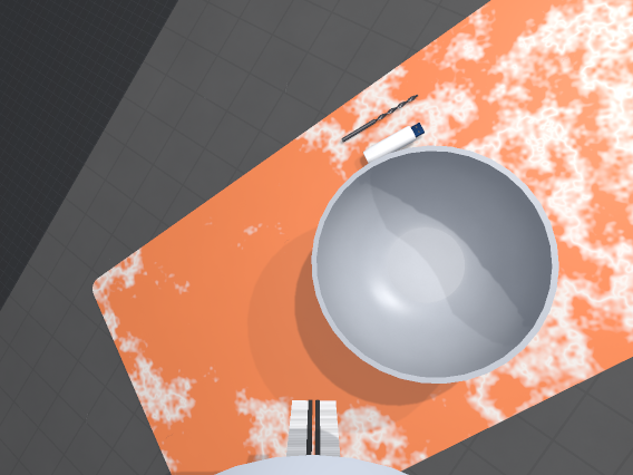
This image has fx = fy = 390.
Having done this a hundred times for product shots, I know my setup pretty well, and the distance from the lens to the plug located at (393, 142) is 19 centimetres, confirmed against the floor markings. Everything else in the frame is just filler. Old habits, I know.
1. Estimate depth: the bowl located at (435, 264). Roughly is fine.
18 centimetres from the camera.
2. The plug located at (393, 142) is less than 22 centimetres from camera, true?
Yes.
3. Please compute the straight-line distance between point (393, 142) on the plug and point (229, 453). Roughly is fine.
18 centimetres
